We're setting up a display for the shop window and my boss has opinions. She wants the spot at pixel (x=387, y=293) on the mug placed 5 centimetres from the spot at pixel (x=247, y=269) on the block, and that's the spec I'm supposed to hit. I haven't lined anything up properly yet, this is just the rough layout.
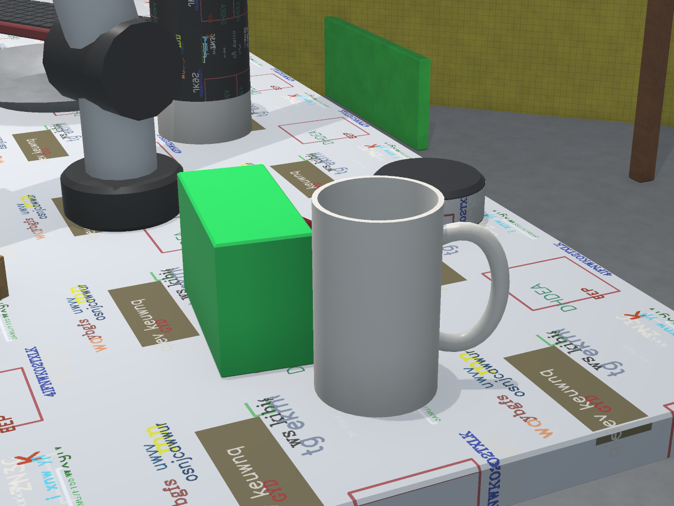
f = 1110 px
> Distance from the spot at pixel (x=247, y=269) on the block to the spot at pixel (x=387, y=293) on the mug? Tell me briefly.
Estimated: 9 centimetres.
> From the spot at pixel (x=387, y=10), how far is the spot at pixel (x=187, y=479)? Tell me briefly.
Roughly 313 centimetres in a straight line.
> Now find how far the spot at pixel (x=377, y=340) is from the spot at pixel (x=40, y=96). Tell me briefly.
Just about 70 centimetres.
